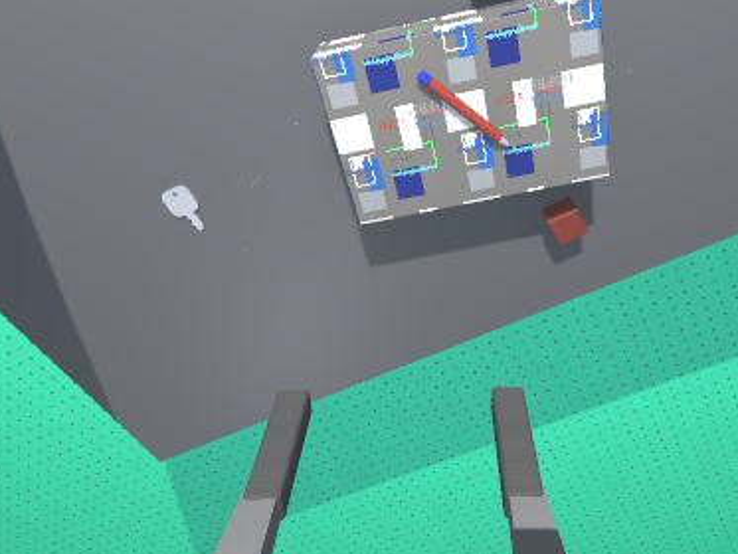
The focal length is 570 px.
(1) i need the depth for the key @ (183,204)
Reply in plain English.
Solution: It's 20.4in away.
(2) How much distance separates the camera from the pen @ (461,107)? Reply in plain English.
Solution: Looks like 15.4in.
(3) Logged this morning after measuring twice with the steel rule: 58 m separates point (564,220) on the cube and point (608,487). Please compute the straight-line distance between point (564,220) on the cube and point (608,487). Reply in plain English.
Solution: Roughly 58.5in. The 58 m figure must have the wrong number or unit.
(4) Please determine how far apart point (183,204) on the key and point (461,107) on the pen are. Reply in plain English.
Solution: Around 10.5in, point to point.
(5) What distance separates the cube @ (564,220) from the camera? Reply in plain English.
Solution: Maybe 18.7in.
